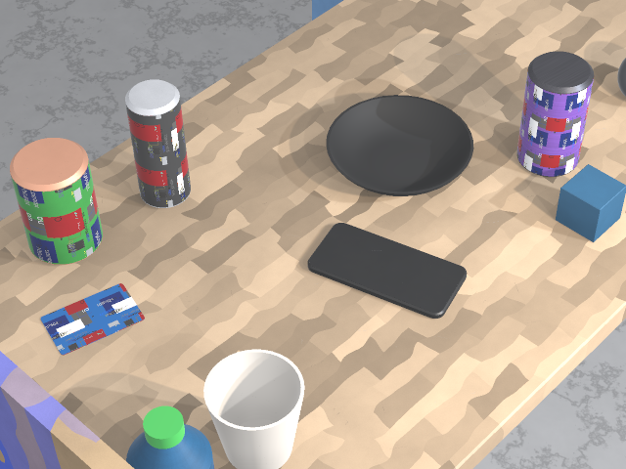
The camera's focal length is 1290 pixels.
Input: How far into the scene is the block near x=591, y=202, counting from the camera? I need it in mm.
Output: 1260 millimetres
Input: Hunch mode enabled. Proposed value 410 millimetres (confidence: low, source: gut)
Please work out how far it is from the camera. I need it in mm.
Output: 1260 millimetres
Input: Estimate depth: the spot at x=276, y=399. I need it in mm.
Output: 1119 millimetres
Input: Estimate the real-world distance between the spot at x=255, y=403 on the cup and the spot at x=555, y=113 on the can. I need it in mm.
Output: 428 millimetres
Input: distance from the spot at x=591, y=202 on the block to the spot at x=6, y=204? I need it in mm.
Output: 1674 millimetres
